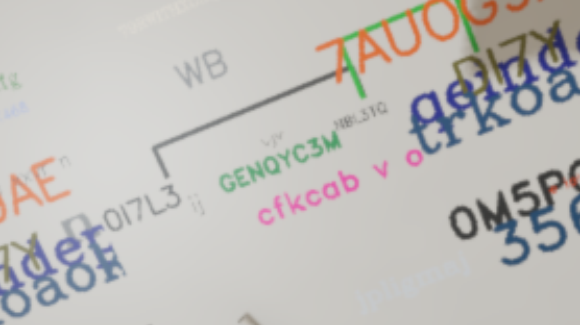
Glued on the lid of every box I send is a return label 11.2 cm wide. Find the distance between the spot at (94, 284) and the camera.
It's roughly 29.5 cm from the lens.
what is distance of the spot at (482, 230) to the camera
The spot at (482, 230) sits about 28.4 cm away.
